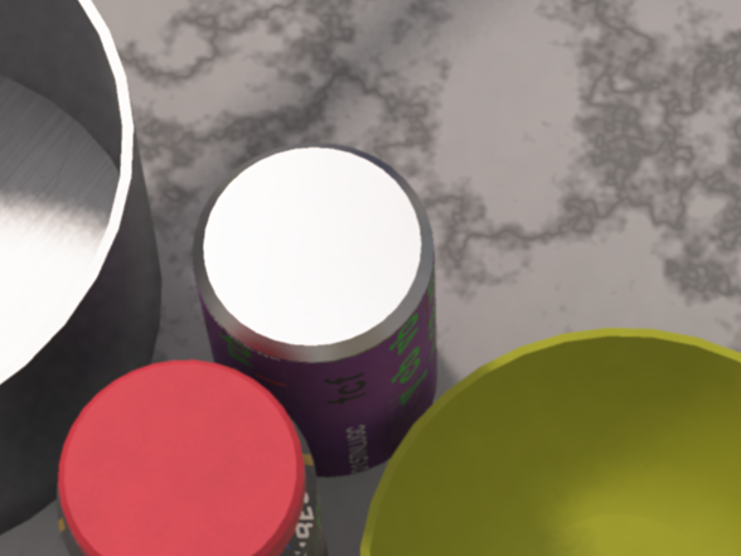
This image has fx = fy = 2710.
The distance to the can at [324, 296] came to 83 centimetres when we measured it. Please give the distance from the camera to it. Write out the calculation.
Distance from the camera = 83.0 cm, as given
Answer: 83.0 cm
